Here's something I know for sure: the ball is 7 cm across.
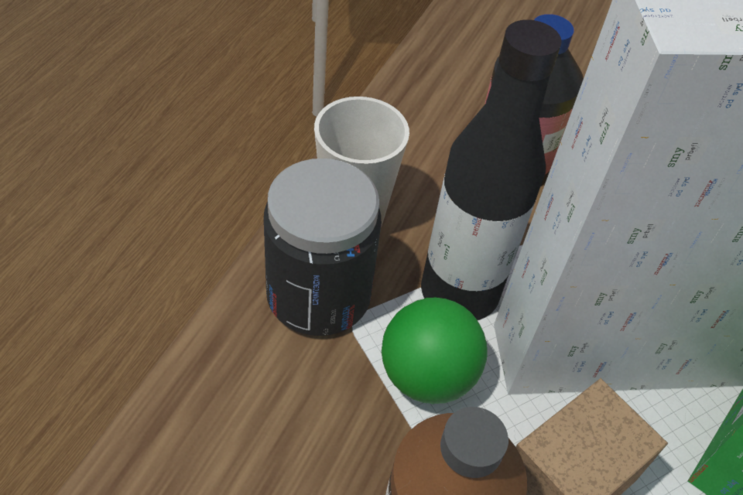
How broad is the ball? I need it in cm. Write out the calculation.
Real span ≈ 7.0 cm, as given
There's nothing to calculate: the width is 7.0 cm.
